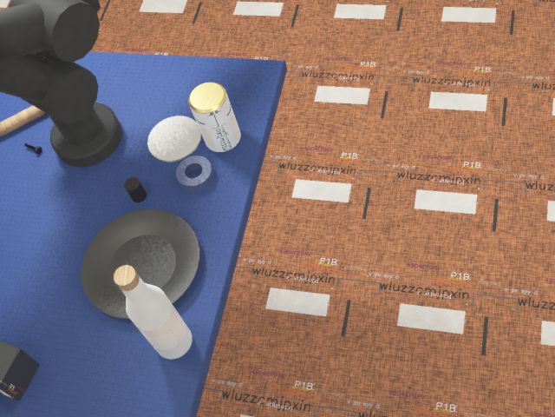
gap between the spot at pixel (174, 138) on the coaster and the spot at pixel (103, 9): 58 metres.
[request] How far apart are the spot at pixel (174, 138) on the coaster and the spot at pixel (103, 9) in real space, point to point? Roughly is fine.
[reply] I think there's been a mix-up: it looks like 1.7 metres, not 58 metres.
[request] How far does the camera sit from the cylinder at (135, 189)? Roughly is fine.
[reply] approx. 1.4 metres
